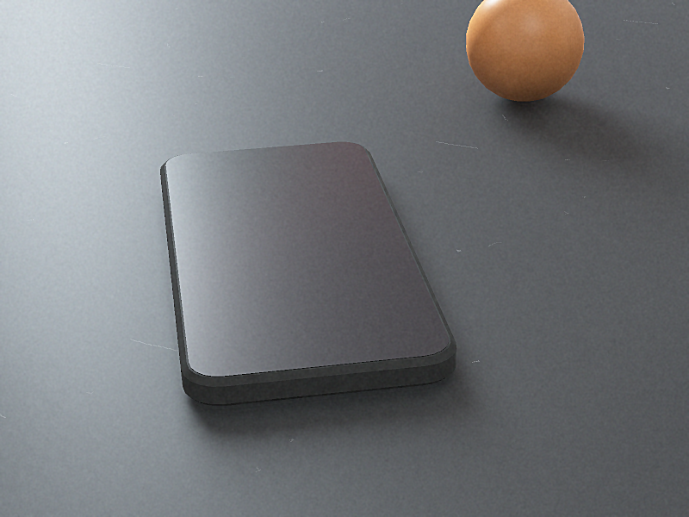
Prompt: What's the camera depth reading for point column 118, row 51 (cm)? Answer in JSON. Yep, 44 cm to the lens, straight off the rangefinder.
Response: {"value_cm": 44}

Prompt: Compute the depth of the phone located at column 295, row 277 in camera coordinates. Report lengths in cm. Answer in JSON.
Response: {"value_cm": 29}

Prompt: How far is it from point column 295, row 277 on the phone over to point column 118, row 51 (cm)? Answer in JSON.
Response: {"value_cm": 18}

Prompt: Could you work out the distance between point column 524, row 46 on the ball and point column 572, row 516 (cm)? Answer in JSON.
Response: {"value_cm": 18}

